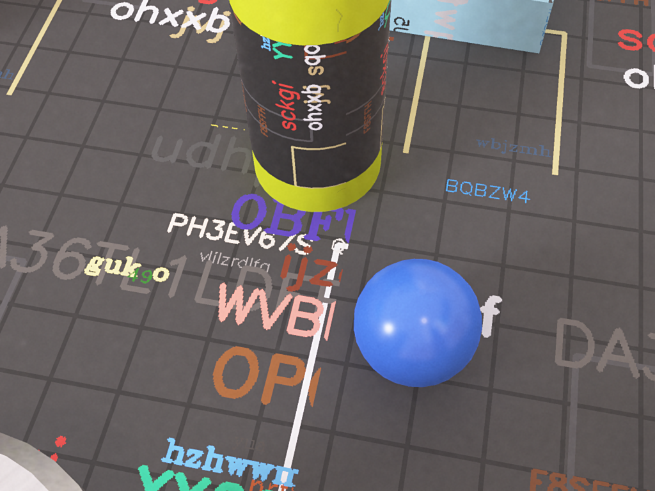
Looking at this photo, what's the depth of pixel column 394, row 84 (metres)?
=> Approximately 0.335 m.
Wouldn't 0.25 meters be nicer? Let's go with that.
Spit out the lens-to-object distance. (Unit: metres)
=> Approximately 0.335 m.
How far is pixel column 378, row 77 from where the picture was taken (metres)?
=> Approximately 0.259 m.
